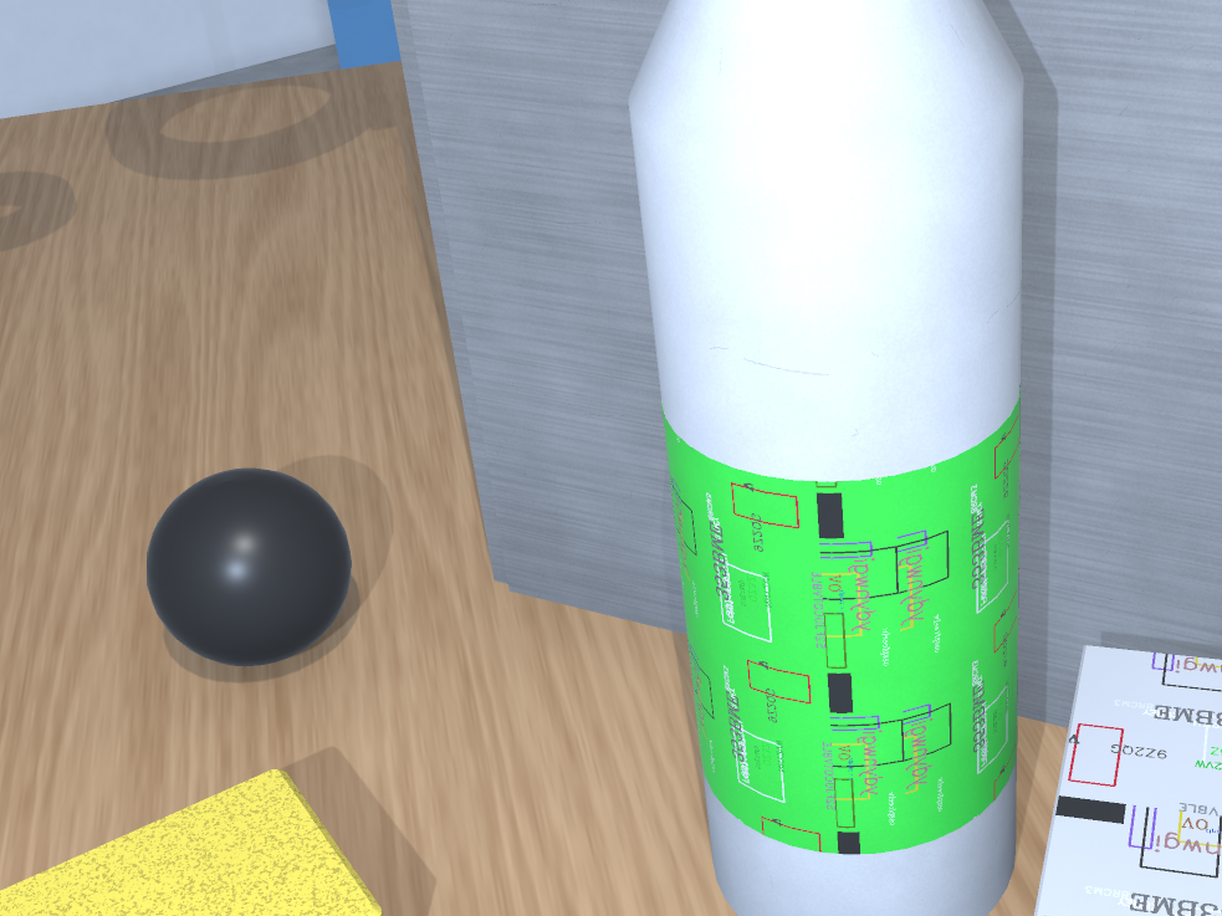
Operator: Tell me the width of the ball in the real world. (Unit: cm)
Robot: Around 6.5 cm.
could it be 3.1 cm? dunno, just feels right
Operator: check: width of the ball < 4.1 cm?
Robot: No.
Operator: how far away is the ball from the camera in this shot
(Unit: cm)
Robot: Around 57.7 cm.
